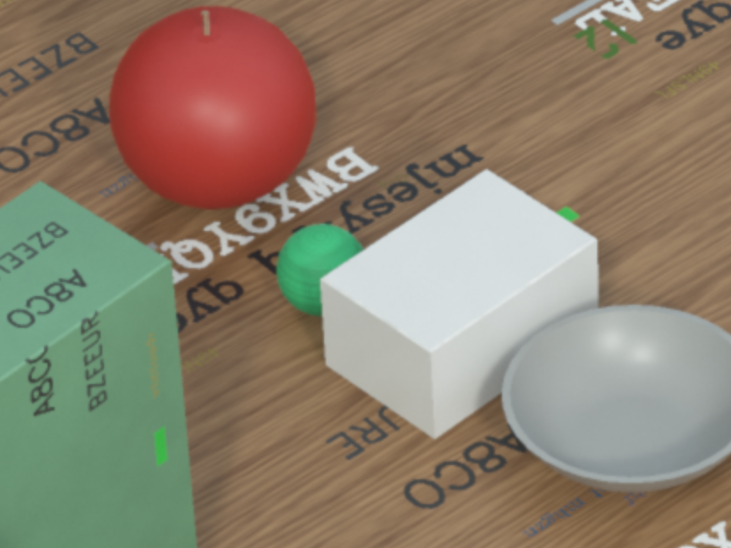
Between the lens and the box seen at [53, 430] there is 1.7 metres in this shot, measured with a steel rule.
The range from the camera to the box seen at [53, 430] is 1.7 metres.
